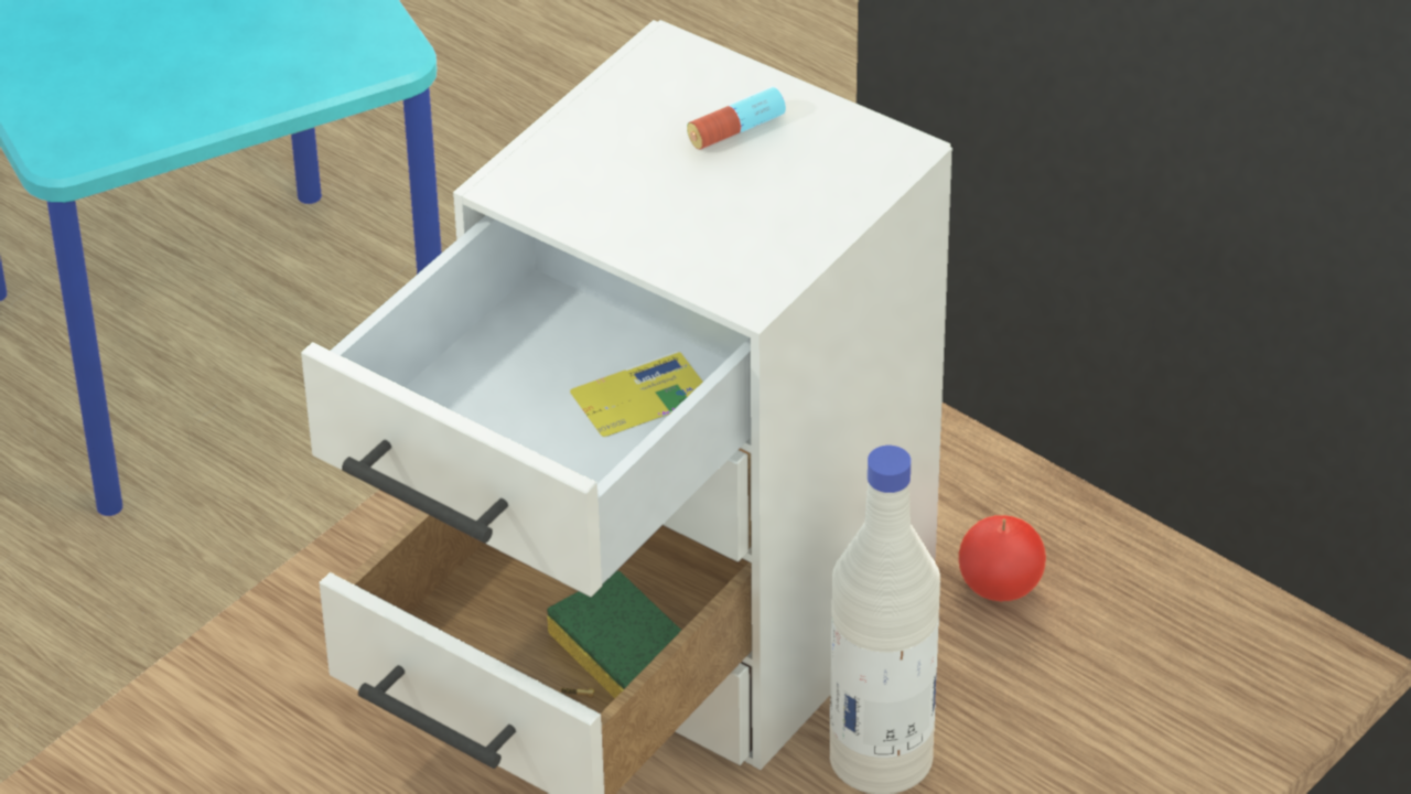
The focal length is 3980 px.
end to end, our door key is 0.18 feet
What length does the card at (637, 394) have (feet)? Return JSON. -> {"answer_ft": 0.3}
